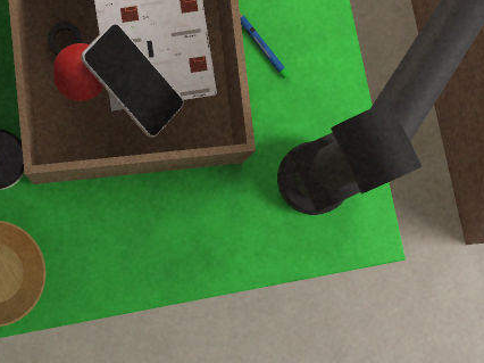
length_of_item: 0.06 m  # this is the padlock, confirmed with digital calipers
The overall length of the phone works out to 0.15 m.
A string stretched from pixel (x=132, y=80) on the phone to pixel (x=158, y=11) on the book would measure 0.1 m.
